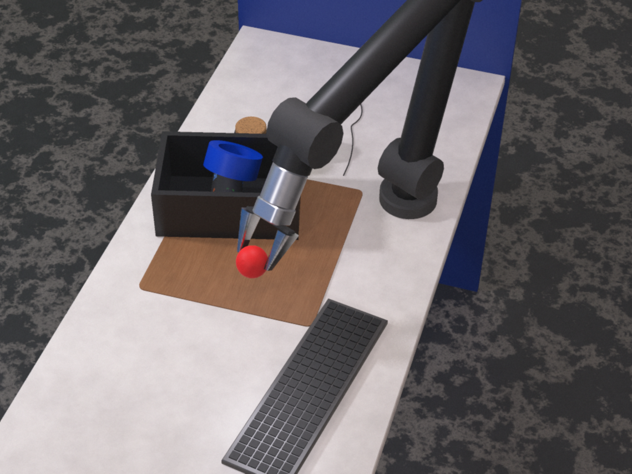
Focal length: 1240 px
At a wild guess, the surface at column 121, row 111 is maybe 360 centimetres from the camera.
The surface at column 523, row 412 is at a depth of 324 centimetres.
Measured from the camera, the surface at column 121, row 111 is 411 centimetres away.
